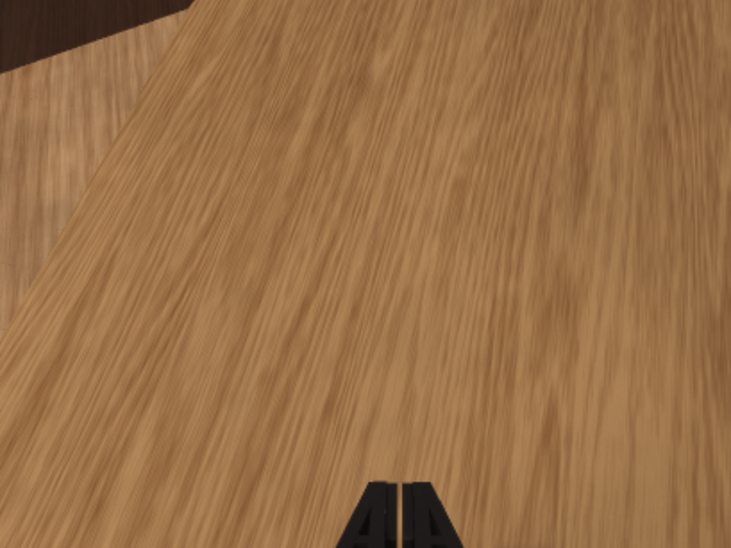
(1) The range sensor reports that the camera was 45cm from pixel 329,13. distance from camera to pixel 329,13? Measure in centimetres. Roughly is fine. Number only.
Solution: 45
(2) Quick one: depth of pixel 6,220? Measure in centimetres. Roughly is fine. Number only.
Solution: 41
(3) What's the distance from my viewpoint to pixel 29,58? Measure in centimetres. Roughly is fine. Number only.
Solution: 235
